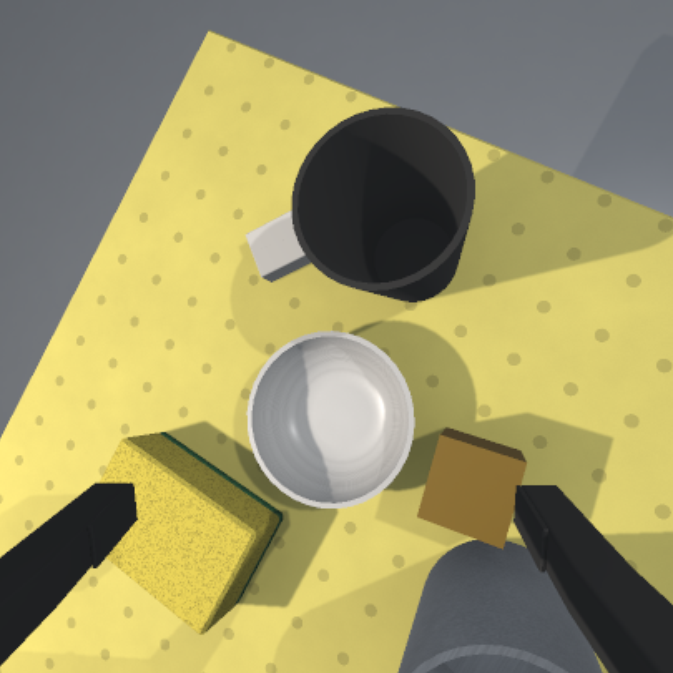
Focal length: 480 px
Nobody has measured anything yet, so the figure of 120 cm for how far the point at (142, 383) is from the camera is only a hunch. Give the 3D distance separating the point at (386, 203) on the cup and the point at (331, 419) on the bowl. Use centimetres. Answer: 13.2 cm
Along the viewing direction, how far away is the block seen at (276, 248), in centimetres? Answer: 30.4 cm
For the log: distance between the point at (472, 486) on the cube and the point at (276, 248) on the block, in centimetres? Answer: 17.9 cm
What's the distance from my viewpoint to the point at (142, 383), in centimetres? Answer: 34.4 cm
